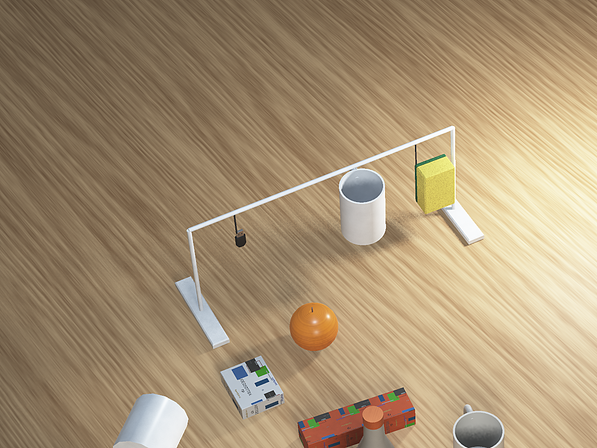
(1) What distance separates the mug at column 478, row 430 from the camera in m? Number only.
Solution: 2.92
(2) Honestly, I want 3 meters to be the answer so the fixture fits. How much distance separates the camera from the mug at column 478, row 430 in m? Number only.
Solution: 2.92
